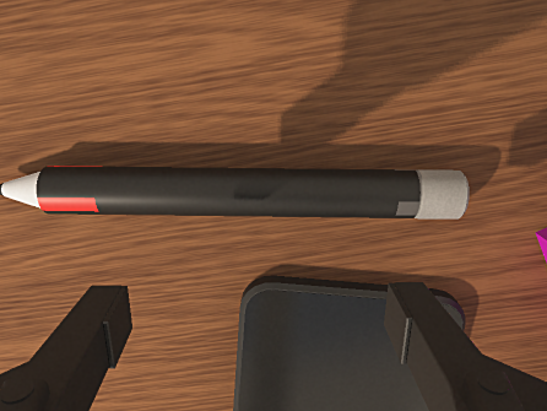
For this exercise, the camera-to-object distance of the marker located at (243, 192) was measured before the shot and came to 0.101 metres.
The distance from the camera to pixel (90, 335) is 0.066 metres.
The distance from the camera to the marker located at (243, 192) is 0.101 metres.
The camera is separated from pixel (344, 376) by 0.123 metres.
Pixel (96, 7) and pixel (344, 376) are 0.111 metres apart.
